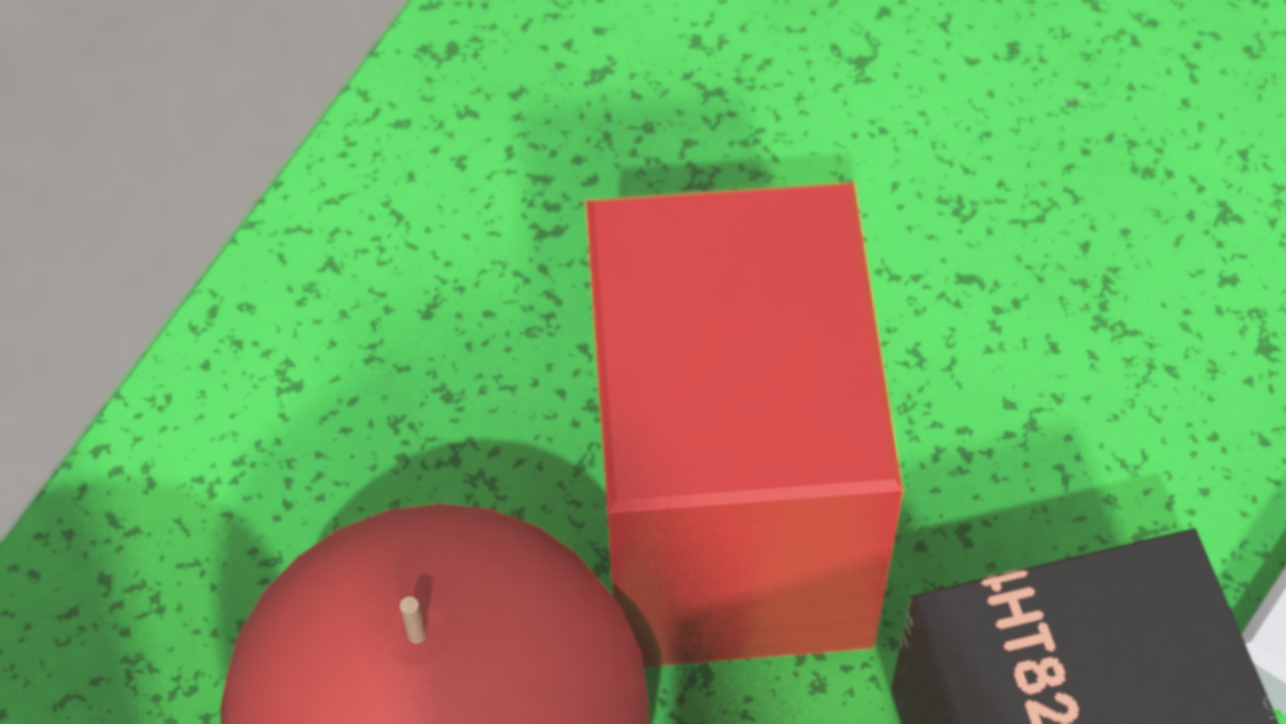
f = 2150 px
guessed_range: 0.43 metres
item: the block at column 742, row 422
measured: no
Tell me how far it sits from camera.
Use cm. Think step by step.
Actual size ≈ 4.4 cm
Opposite edges: (602, 434), (889, 413)
Size in the image = sqrt((889 - 602)^2 + (434 - 413)^2) = 288 px
Distance from the camera = focal length * actual size / size in the image = 2150 * 4.4 / 288 = 32.8 cm
